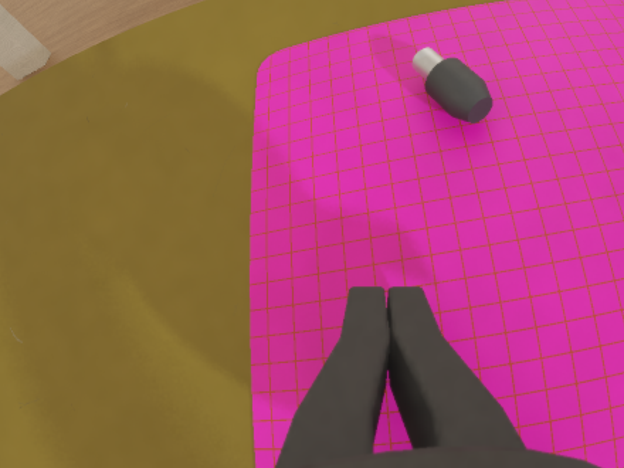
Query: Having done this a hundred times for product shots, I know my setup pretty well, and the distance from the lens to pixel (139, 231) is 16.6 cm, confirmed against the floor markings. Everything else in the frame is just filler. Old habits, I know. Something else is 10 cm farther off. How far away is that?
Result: 26.6 cm
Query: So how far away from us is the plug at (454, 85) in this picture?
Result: approximately 12.3 cm
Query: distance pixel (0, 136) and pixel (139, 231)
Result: approximately 19.8 cm
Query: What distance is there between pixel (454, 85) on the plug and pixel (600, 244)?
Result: approximately 6.4 cm
